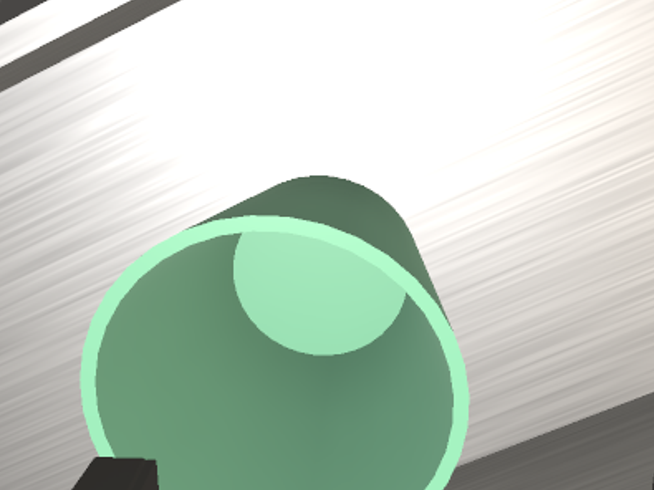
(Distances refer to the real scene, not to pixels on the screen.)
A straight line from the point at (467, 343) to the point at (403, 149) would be 5.7 cm long.
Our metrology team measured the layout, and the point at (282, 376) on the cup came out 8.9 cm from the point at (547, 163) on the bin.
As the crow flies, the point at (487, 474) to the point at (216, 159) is 11.4 cm.
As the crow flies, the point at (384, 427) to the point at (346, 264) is 5 cm.
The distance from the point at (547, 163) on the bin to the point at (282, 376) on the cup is 8.9 cm.
